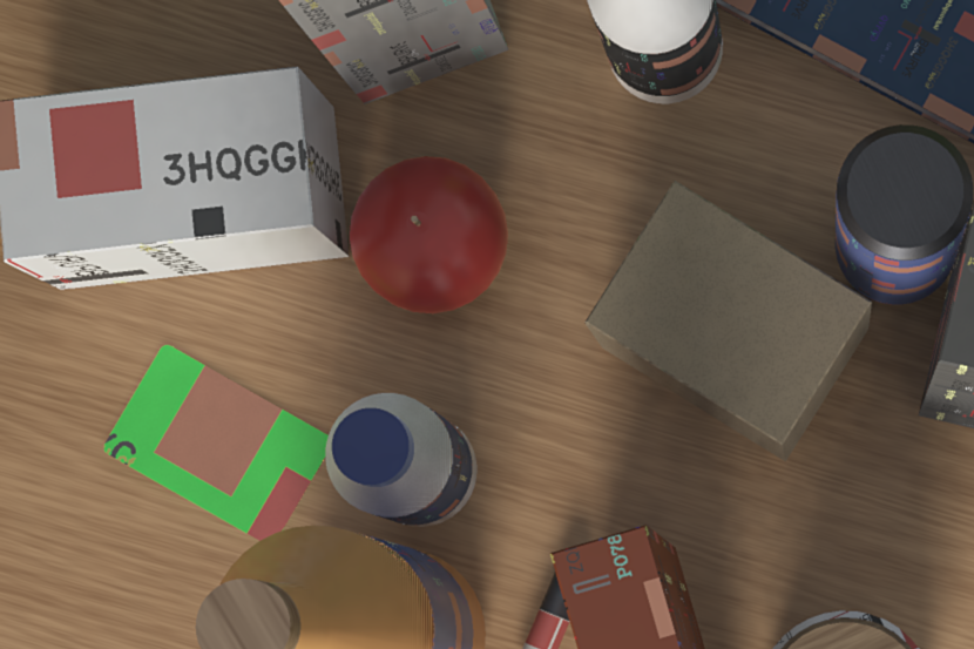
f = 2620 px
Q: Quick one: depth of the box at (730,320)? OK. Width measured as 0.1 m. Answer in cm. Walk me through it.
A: Actual size = 10.0 cm (your figure)
Endpoints: (626, 256), (833, 384)
Size in pixels = √((833 - 626)² + (384 - 256)²) = 243 px
Distance from the camera = focal length · actual size / size in pixels = 2620 · 10.0 / 243 = 107.8 cm
